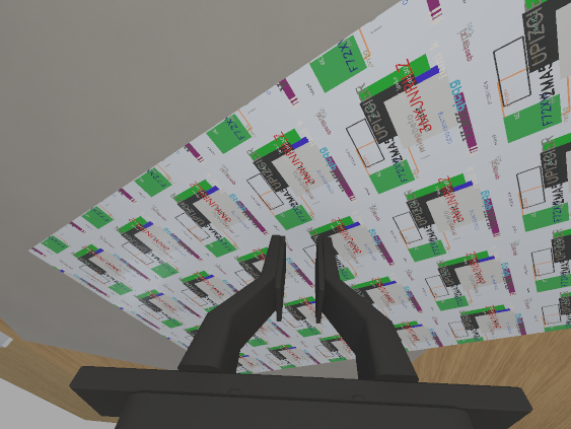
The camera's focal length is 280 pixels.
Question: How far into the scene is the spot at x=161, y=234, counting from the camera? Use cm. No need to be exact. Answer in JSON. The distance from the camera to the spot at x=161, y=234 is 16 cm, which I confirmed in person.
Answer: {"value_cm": 16}

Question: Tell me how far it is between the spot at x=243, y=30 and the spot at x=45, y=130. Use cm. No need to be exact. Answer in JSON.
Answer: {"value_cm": 10}

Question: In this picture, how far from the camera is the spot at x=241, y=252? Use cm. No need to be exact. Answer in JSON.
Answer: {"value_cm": 16}

